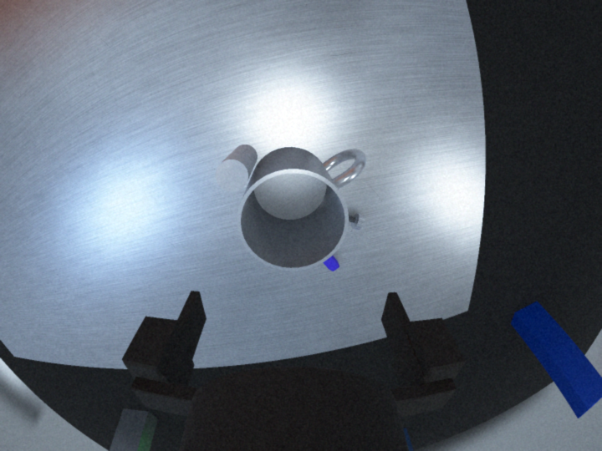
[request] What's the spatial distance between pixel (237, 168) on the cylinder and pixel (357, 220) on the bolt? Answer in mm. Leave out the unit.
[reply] 156
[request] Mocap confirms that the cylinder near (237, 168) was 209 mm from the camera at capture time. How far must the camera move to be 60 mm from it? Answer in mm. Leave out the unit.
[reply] 149
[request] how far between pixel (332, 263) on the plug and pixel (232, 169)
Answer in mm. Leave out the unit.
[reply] 183
